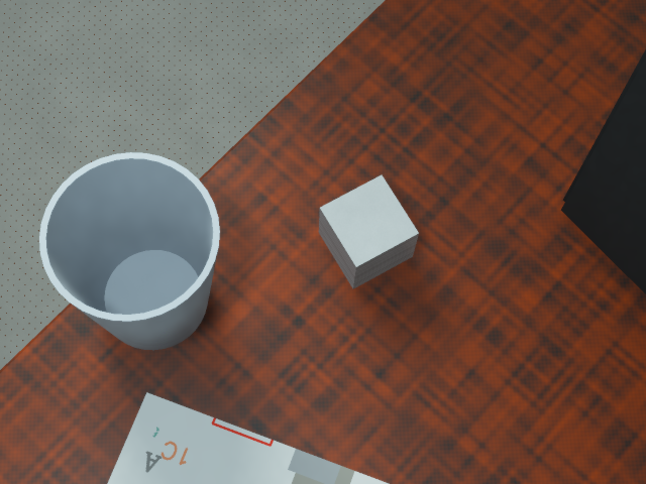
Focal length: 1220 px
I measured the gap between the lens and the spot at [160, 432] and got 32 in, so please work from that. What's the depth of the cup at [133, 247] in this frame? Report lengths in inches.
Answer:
34.5
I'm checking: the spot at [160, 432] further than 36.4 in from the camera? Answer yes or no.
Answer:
no
